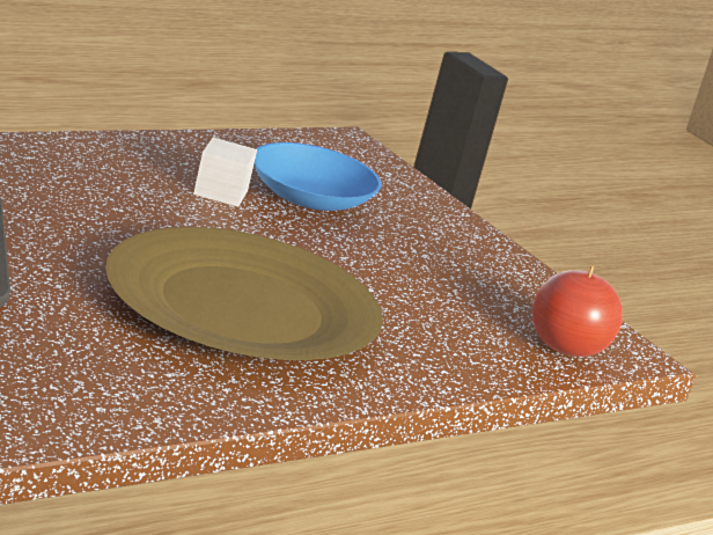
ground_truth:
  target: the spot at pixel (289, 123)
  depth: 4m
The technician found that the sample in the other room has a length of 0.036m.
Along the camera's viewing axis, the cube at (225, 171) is 1.69m out.
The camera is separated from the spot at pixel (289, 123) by 4m.
